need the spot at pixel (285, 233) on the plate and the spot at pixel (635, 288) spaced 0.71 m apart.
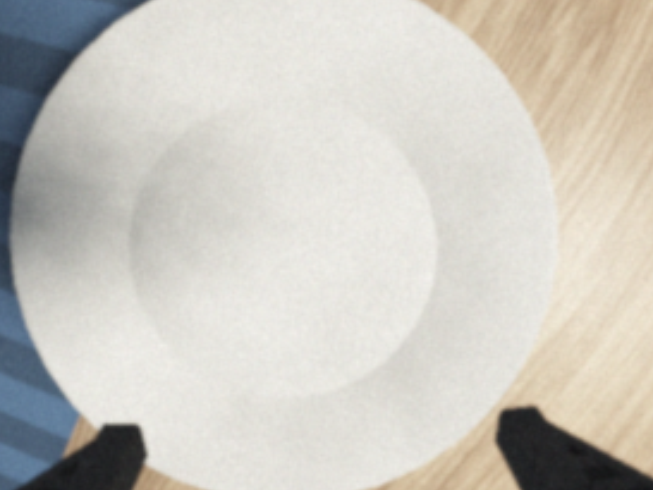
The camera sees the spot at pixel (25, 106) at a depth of 0.163 m.
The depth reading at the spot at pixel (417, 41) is 0.153 m.
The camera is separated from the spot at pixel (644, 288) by 0.193 m.
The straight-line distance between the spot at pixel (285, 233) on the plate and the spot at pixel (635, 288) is 0.147 m.
